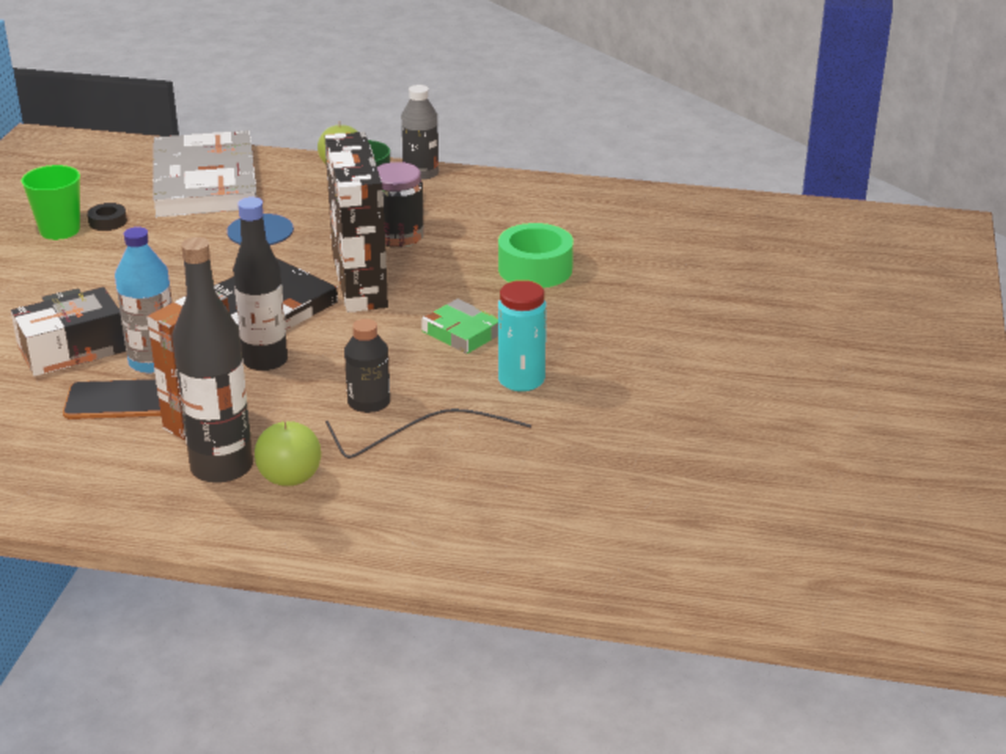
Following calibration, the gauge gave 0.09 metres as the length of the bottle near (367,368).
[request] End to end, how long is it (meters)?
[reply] 0.09 metres
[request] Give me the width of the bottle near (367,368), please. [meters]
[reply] 0.04 metres
